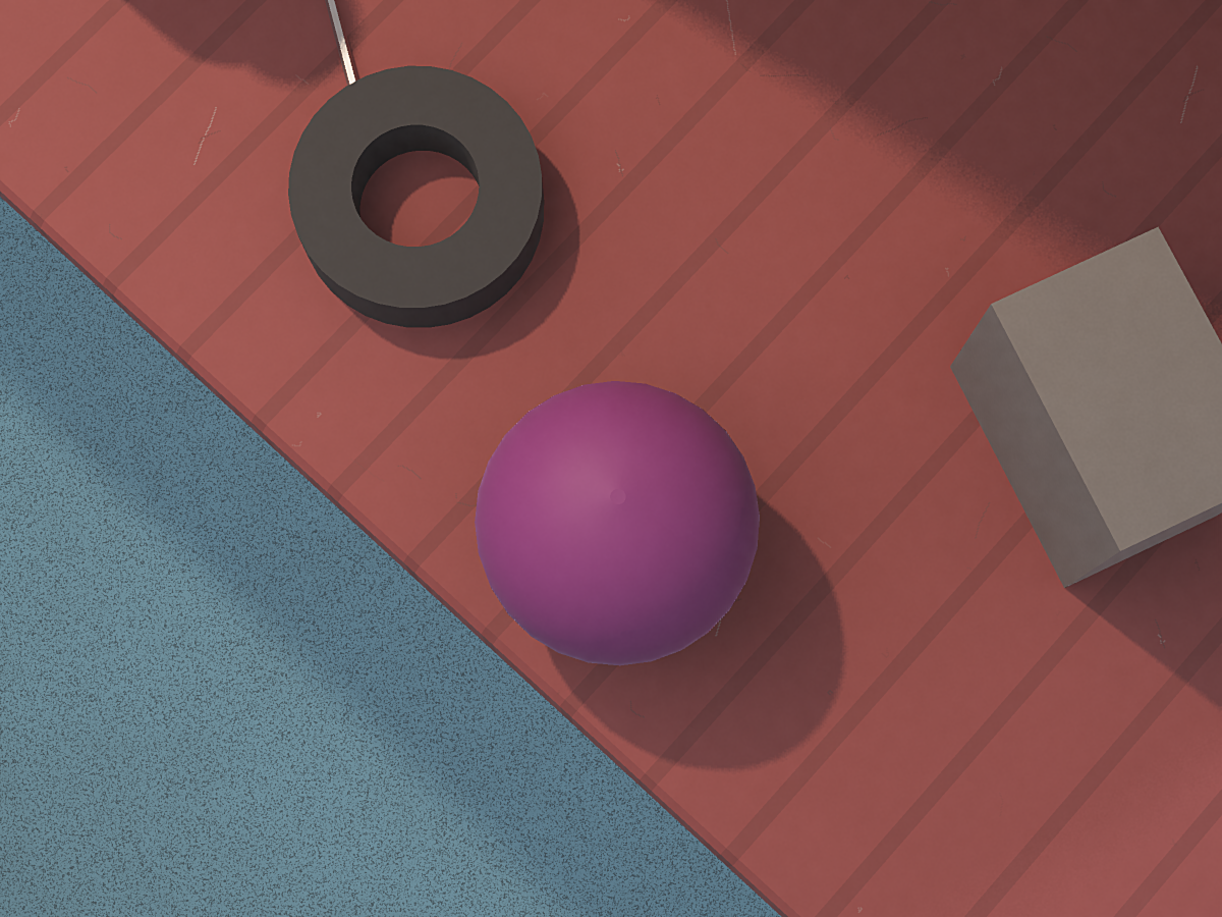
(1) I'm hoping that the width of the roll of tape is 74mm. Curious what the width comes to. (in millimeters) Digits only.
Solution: 63
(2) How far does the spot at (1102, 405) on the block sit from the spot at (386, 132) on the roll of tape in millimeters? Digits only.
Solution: 190
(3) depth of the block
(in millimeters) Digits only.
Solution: 479
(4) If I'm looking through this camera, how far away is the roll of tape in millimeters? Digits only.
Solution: 535
